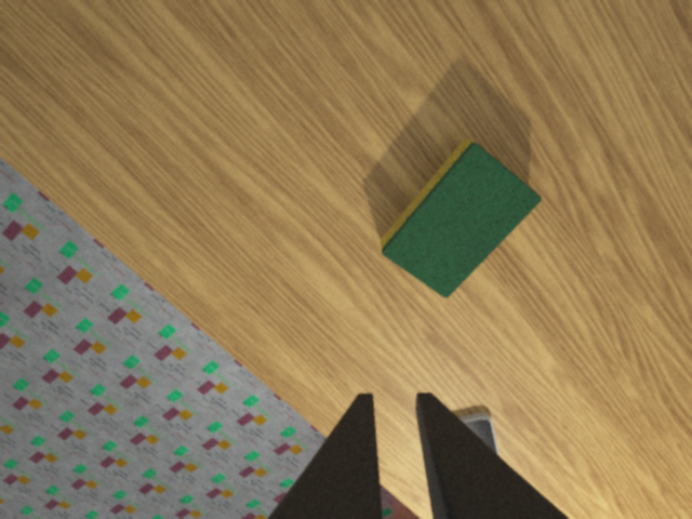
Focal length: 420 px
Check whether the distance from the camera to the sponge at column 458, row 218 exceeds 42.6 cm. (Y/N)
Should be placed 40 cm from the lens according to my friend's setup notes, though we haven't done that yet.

N

